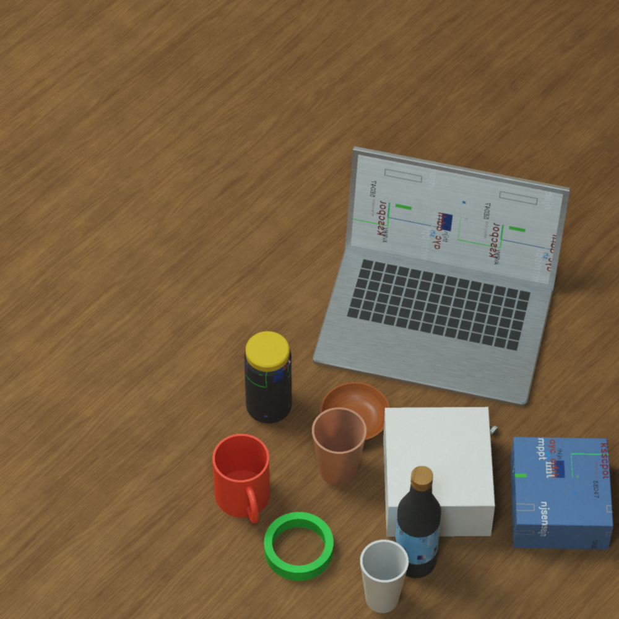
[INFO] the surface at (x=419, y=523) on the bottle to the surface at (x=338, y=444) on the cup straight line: 0.8 feet
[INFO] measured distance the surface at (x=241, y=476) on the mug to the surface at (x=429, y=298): 1.4 feet
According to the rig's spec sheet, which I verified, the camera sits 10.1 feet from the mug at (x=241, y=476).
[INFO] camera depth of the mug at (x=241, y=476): 10.1 feet
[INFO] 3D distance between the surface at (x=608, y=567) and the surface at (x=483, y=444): 0.8 feet
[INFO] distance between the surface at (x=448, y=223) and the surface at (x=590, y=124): 1.2 feet
